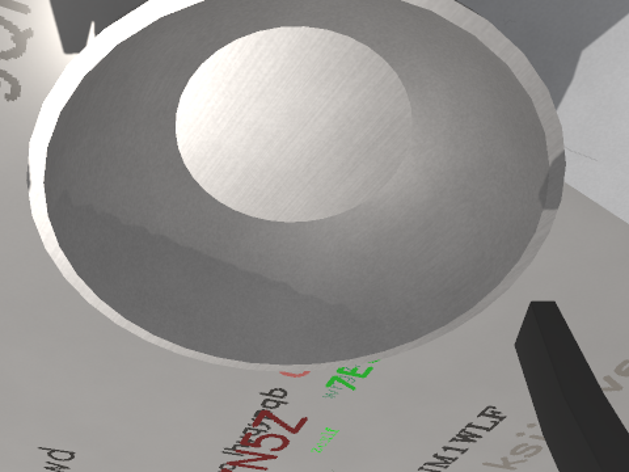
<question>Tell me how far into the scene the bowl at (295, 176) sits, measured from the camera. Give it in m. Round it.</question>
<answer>0.16</answer>
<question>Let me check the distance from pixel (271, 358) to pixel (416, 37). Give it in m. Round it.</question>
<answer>0.08</answer>
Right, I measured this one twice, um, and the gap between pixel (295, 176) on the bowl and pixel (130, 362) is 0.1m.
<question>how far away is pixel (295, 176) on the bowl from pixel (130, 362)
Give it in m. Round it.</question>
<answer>0.1</answer>
